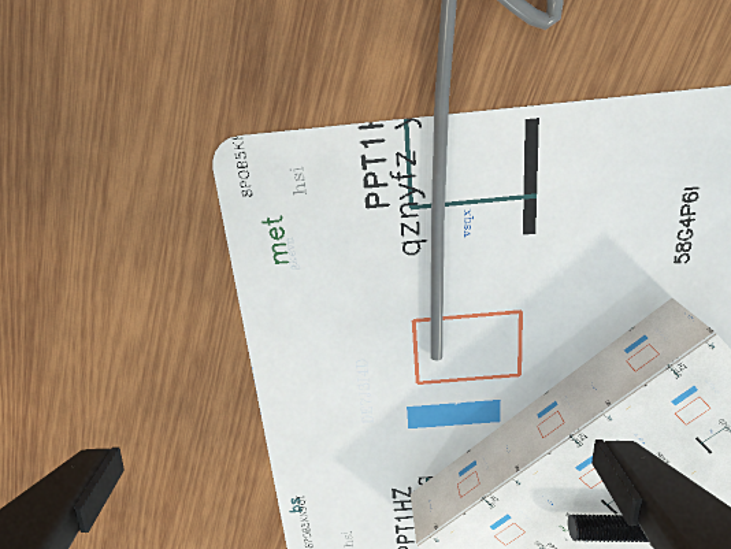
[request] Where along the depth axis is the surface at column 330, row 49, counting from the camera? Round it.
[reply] 9 inches
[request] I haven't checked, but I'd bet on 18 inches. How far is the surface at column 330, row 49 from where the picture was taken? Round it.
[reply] 9 inches
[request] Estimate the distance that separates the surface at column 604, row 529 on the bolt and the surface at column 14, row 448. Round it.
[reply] 12 inches
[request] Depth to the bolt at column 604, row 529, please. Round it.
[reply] 10 inches
